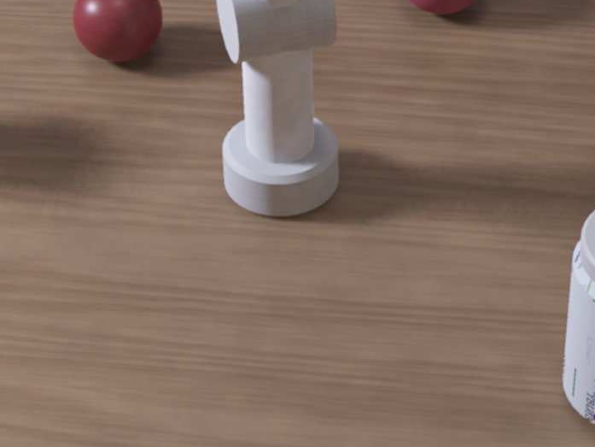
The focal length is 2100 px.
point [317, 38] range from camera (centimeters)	128.9
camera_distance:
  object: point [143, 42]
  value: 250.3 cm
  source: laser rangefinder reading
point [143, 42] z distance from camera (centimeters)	250.3
